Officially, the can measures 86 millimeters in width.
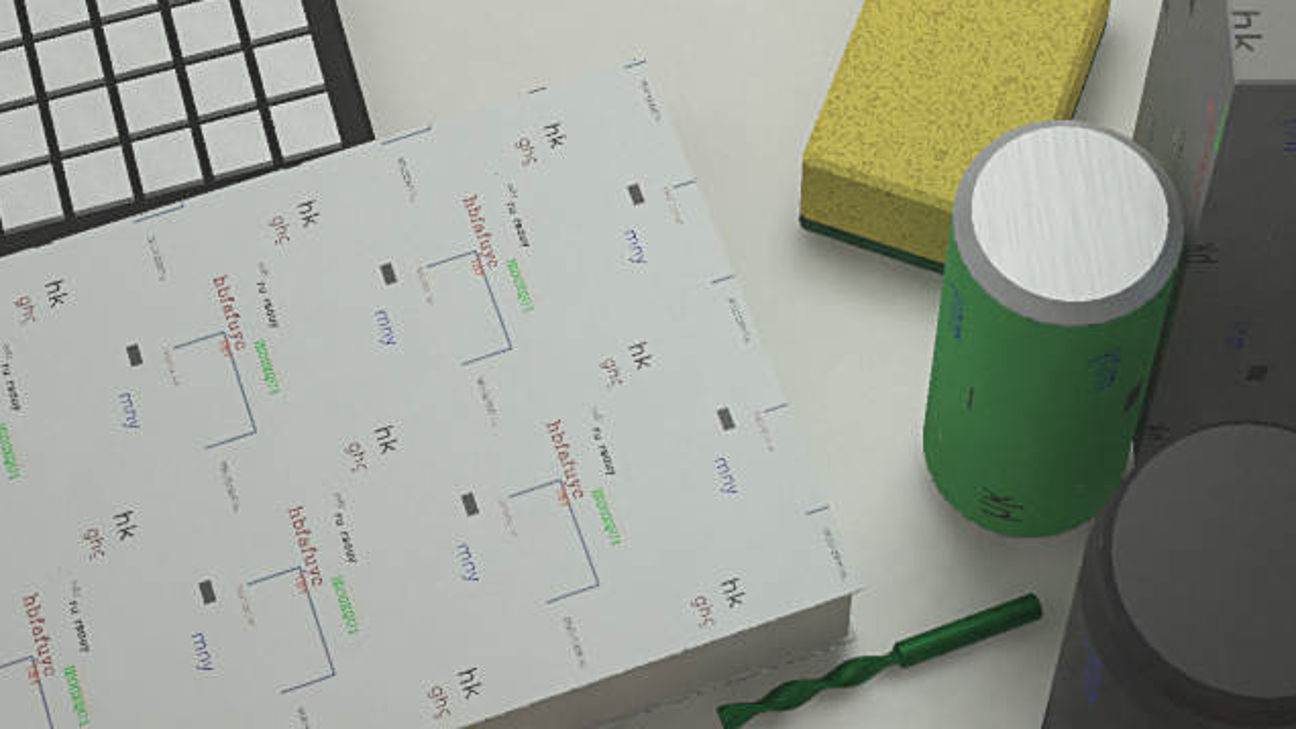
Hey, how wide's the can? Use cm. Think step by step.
Physical size = 8.6 cm, as given
No estimate is needed, so the answer is 8.6 cm.
